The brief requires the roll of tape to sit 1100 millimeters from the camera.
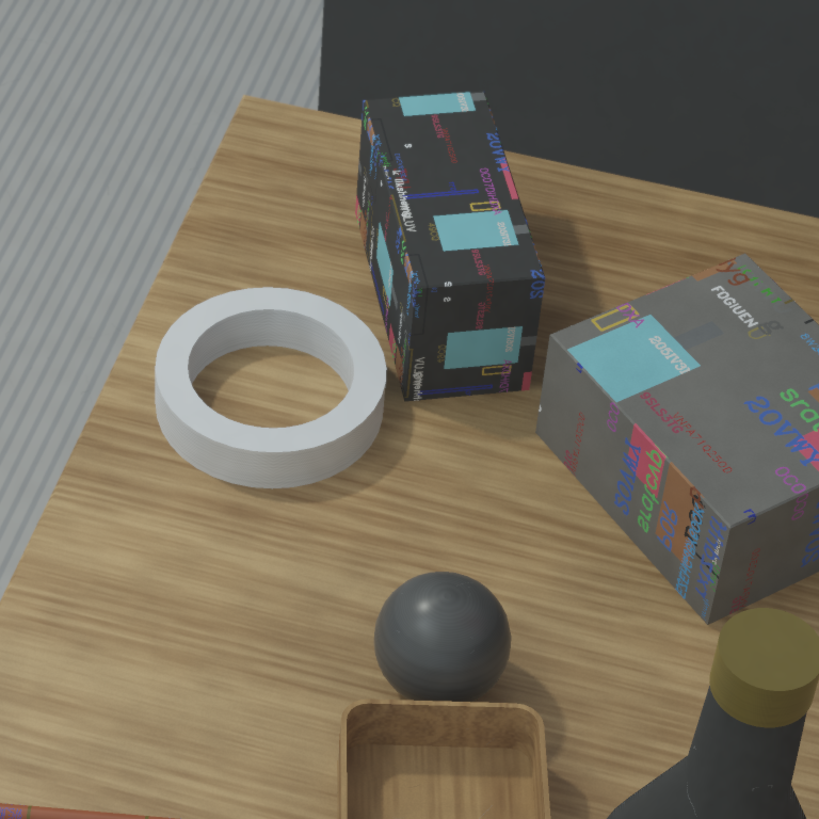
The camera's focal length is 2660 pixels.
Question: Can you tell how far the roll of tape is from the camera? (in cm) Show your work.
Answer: True size ~ 10.3 cm
Endpoints: (156, 387), (384, 387)
Size in the image = 384 - 156 = 228 px
Distance from the camera = focal length * true size / size in the image = 2660 * 10.3 / 228 = 120.2 cm
